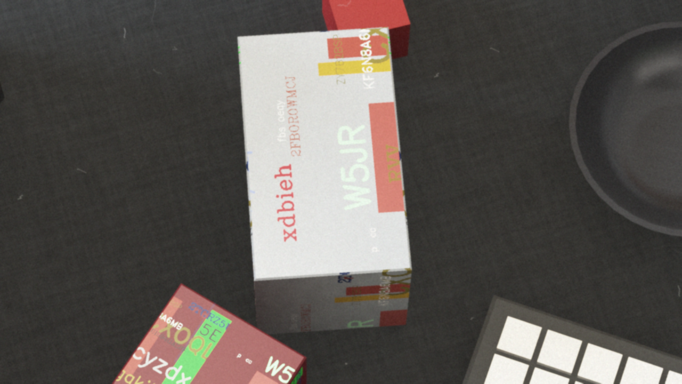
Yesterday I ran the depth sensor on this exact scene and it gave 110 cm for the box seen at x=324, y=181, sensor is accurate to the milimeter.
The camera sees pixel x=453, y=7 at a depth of 122.1 cm.
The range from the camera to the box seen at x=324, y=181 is 110 cm.
